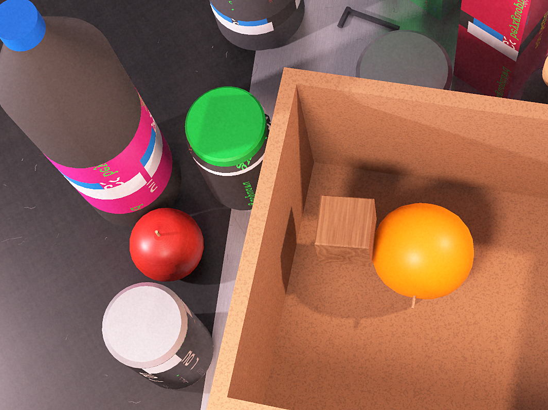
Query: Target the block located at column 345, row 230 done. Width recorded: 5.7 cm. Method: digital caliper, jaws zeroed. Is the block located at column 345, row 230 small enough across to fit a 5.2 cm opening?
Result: nope
